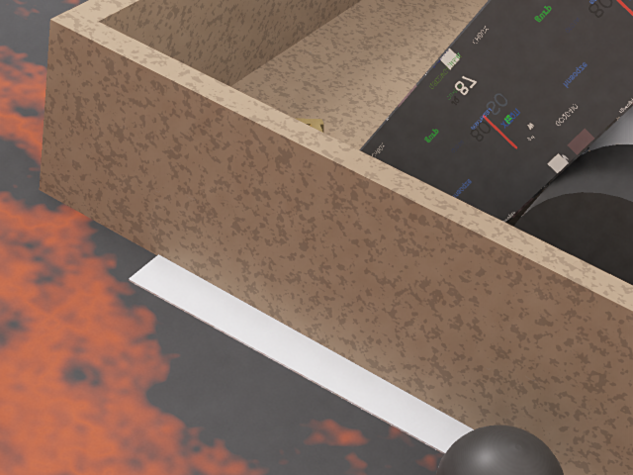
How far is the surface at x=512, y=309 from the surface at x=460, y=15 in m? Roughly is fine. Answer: Around 0.3 m.
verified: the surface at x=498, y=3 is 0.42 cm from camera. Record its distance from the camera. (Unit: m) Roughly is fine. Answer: That 0.42 cm doesn't fit this picture. I'd estimate 0.42 m.
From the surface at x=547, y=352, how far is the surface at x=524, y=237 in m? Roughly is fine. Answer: ~0.04 m
